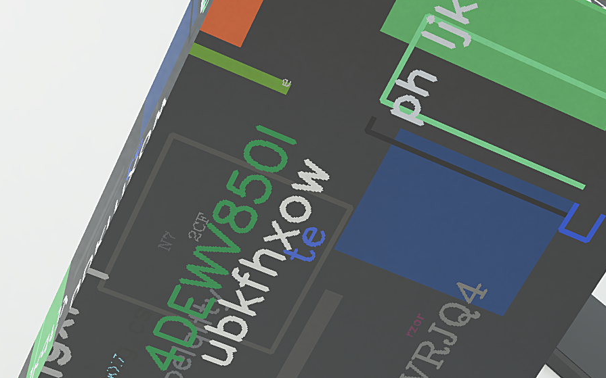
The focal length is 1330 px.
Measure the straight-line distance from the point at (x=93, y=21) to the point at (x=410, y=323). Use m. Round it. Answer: about 0.35 meters
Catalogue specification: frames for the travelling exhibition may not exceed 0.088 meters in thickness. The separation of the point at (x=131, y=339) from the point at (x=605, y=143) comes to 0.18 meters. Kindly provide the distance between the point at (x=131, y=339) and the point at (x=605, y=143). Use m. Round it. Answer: 0.18 meters
